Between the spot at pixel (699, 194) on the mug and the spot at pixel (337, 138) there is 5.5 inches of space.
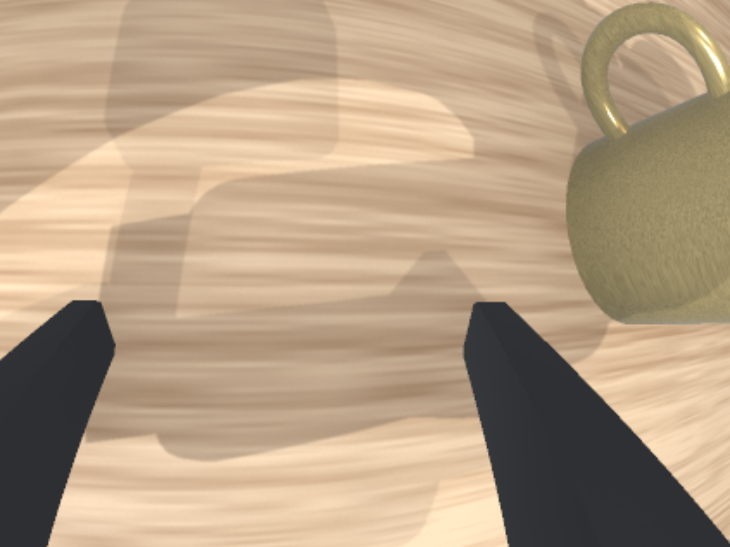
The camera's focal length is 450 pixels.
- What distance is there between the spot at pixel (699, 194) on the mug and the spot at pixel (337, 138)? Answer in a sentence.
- I get 5.5 inches.
